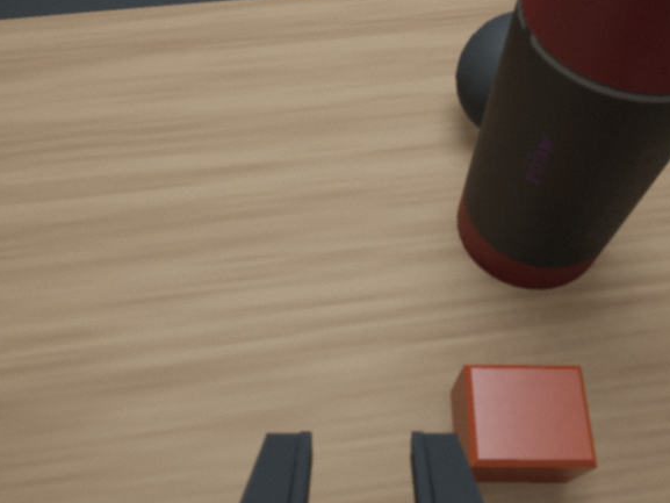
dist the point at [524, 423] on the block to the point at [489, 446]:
1 centimeter
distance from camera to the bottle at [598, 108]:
12.2 centimeters
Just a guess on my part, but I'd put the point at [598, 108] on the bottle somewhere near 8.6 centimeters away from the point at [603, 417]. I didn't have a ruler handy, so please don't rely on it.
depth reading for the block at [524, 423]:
14.7 centimeters
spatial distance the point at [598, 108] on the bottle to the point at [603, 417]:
9.2 centimeters
